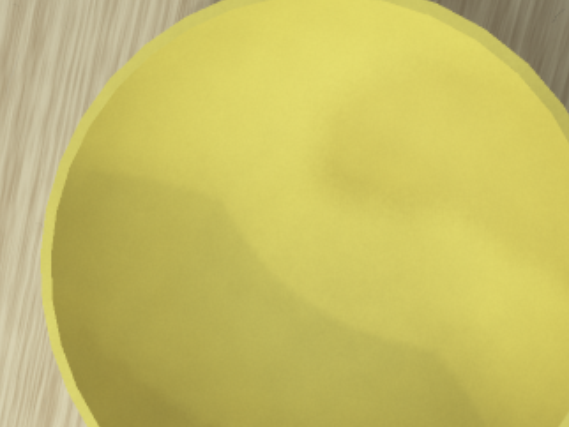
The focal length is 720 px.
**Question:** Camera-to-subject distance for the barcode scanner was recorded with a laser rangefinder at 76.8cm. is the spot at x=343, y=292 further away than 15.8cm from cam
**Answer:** yep

